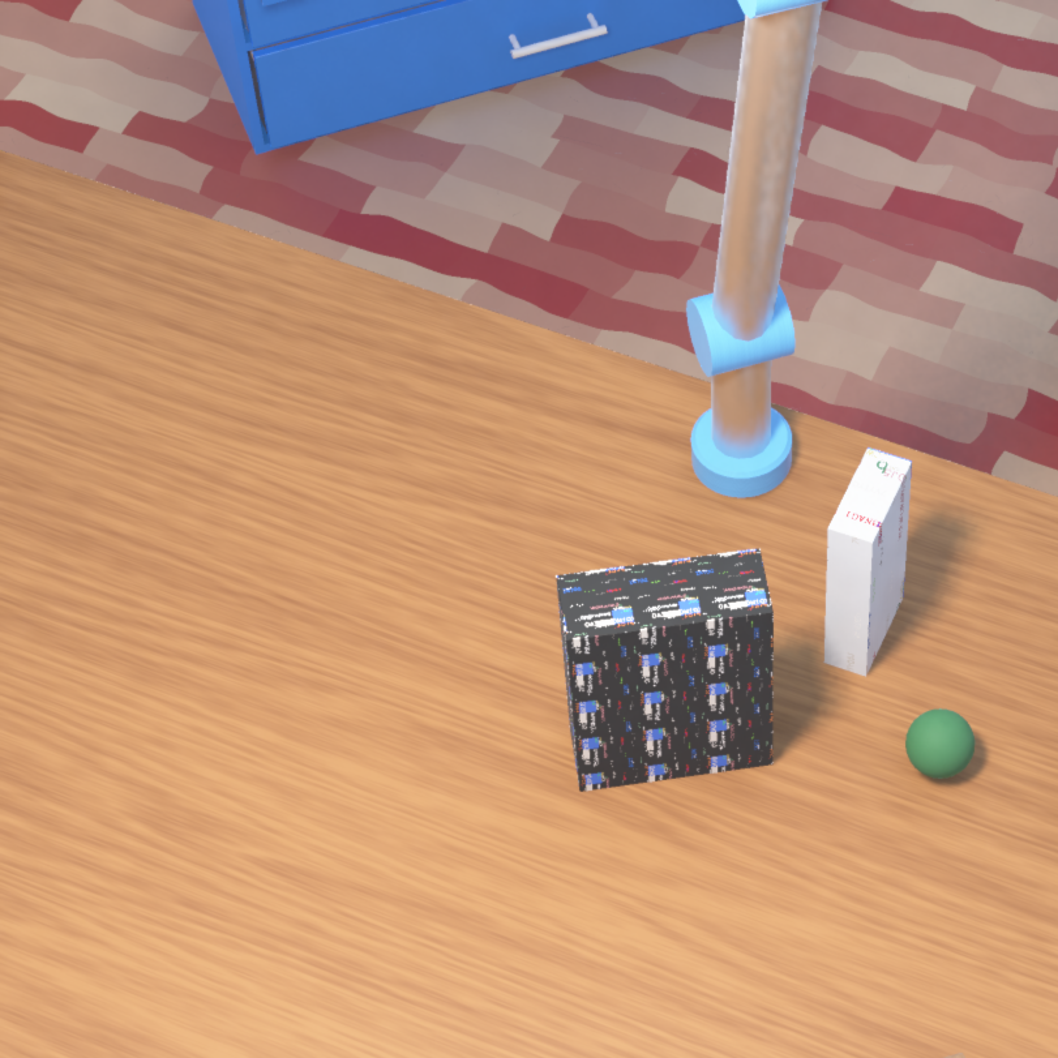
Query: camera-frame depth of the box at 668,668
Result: 234 cm.
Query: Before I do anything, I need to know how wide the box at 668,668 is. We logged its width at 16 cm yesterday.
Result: 16 cm.
